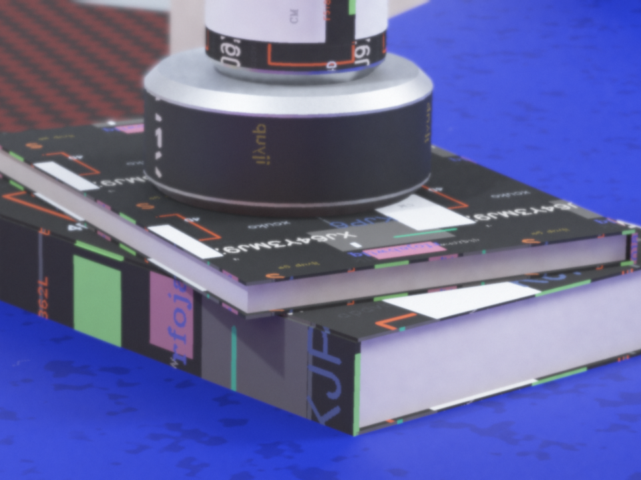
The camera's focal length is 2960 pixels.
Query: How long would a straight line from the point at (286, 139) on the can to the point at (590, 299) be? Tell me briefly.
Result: I'd say 9.6 centimeters.
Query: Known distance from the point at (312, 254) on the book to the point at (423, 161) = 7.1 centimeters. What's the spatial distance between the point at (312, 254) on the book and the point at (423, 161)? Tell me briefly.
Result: I get 7.1 centimeters.
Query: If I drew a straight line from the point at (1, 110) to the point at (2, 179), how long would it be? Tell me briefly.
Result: It comes to 412.7 centimeters.
